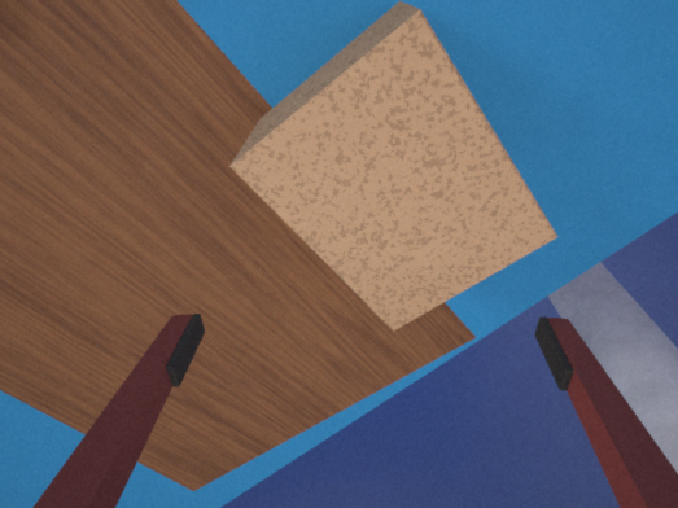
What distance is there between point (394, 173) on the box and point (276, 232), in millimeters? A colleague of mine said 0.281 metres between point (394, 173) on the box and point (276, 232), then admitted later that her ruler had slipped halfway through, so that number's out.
Approximately 94 mm.
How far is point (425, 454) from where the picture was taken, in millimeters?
Depth: 1700 mm.
